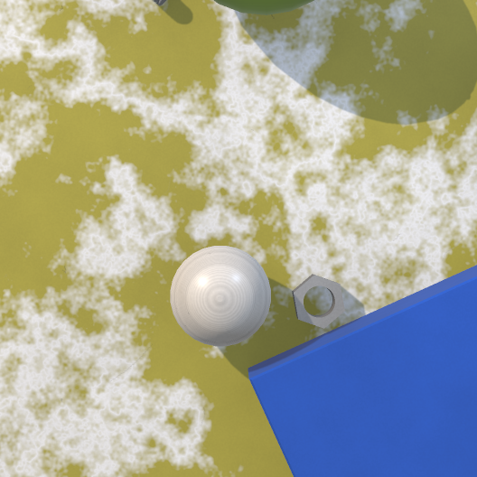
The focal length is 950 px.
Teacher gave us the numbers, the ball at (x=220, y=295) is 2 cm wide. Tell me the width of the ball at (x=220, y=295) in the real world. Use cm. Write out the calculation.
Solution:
Actual size ≈ 2.0 cm, as given
Answer: 2.0 cm
